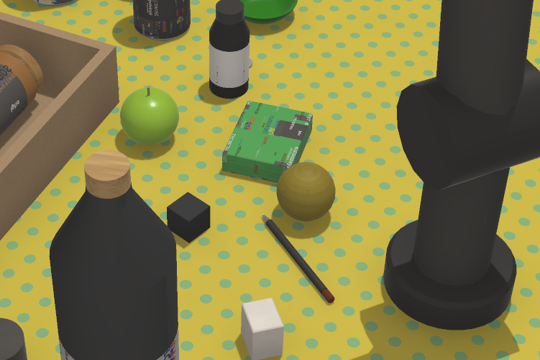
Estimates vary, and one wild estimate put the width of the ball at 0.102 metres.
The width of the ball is 0.055 metres.
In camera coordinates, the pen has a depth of 1.181 metres.
